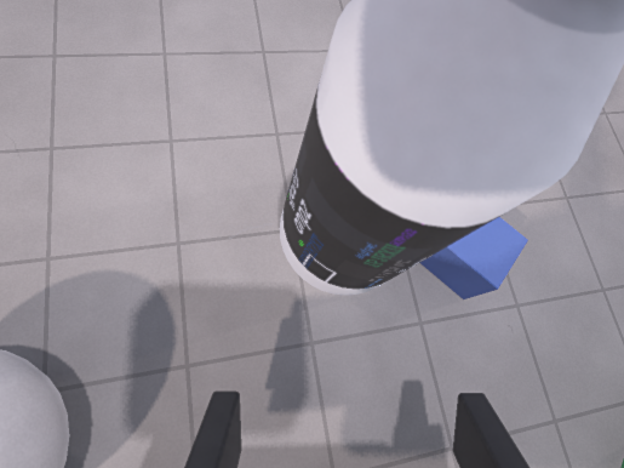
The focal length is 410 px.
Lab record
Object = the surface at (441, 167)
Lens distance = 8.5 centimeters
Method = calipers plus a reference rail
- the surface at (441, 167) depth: 8.5 centimeters
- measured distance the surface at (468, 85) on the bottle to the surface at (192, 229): 16.4 centimeters
